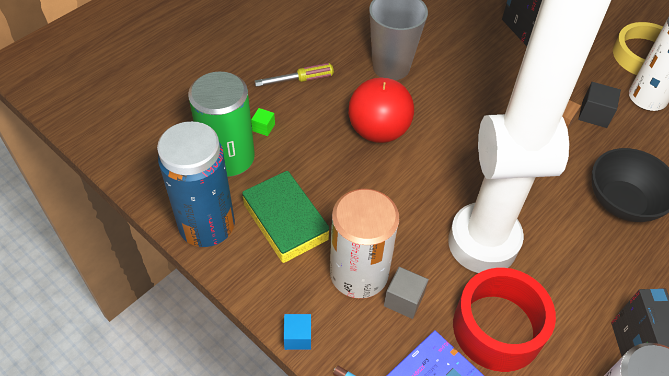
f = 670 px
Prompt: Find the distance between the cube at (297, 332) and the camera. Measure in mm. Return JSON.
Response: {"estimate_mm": 687}

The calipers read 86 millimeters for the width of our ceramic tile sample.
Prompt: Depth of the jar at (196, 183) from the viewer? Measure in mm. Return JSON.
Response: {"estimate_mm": 670}

